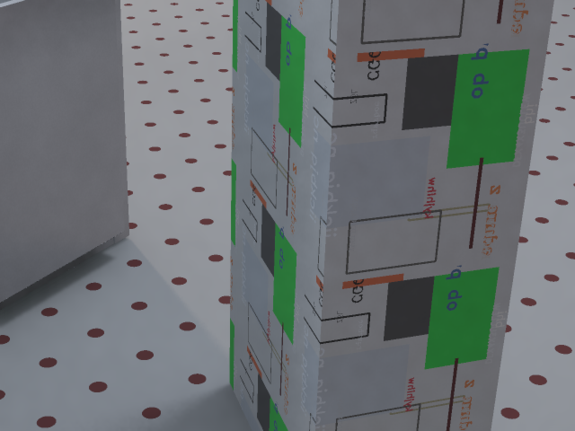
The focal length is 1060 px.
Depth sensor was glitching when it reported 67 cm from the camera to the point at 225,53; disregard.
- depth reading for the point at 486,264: 31.1 cm
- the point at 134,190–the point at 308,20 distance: 30.9 cm
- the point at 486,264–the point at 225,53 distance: 51.1 cm
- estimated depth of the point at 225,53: 79.2 cm
